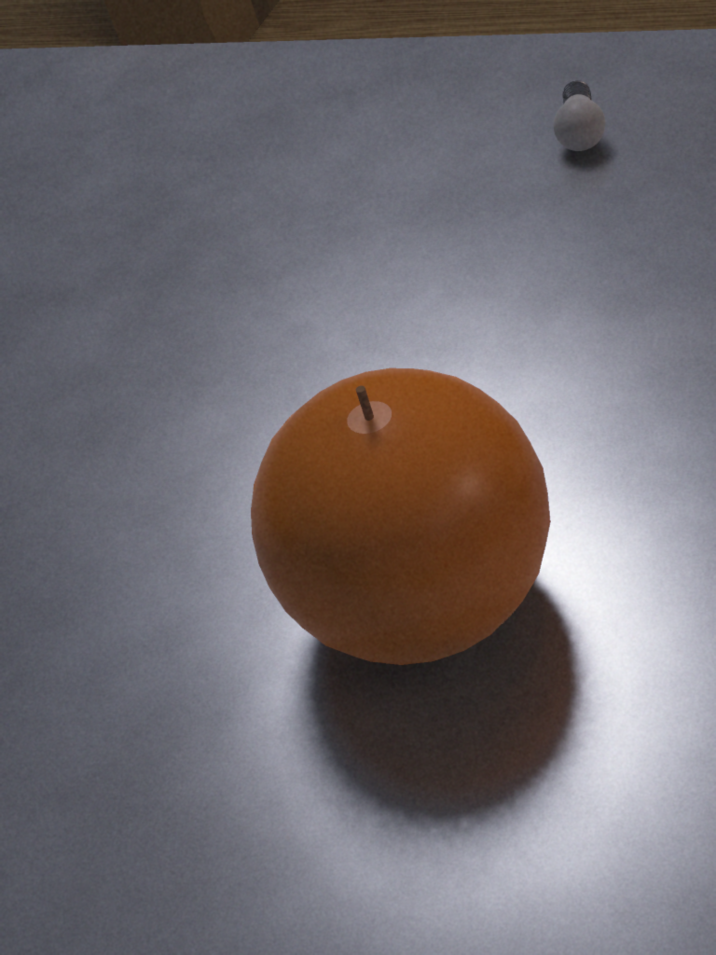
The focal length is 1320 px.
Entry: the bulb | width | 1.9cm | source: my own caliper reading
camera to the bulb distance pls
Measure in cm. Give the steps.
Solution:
Actual size = 1.9 cm (from the question)
Edge pixels: (559, 110), (604, 124)
Size in pixels = sqrt((604 - 559)**2 + (124 - 110)**2) = 47 px
Distance from the camera = focal length * actual size / size in pixels = 1320 * 1.9 / 47 = 53.4 cm
